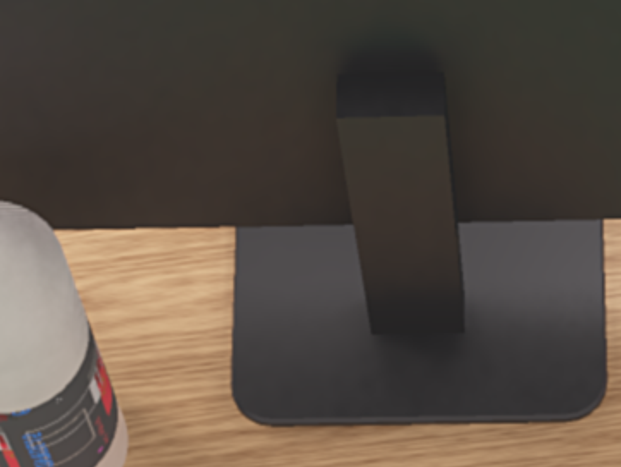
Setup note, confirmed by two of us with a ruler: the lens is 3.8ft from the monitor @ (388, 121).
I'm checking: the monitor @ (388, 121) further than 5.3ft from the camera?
No.

